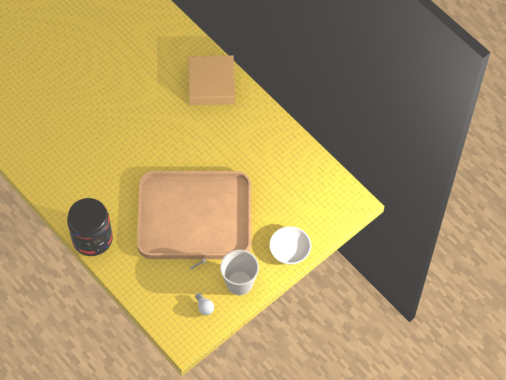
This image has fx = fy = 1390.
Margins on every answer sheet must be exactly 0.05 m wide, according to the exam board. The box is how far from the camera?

about 2.99 m

